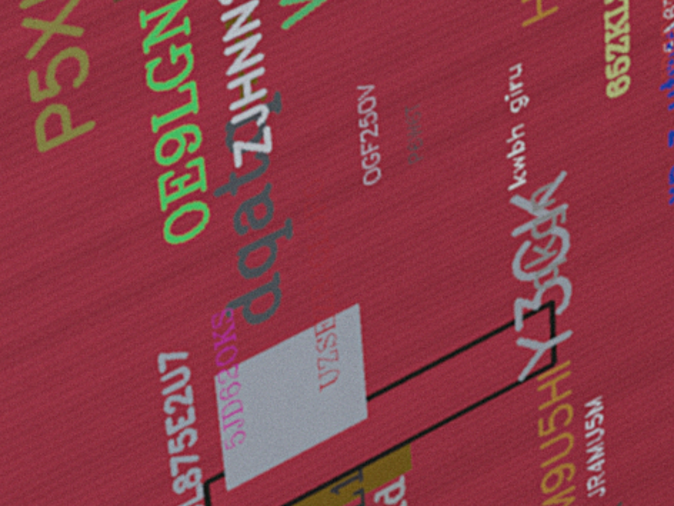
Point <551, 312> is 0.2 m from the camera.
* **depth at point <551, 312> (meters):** 0.2
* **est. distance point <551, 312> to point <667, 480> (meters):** 0.017
